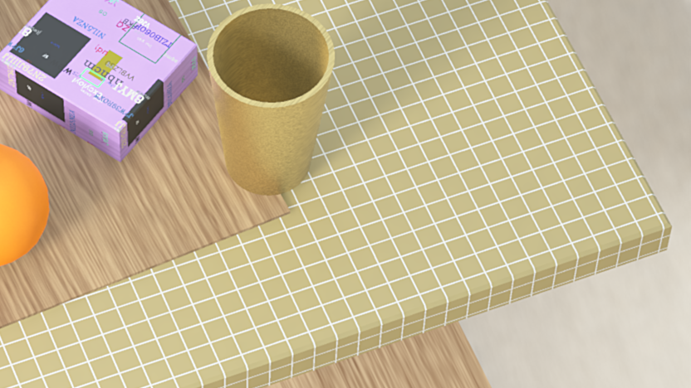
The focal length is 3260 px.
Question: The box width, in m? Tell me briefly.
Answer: Somewhere near 0.09 m.

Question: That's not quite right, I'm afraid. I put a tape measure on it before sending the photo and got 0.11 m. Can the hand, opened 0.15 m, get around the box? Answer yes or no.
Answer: Yes

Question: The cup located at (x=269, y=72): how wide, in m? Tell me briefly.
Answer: 0.07 m

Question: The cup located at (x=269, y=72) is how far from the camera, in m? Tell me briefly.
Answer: 2.15 m from the camera.

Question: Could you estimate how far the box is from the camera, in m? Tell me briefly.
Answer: The depth is 2.18 m.

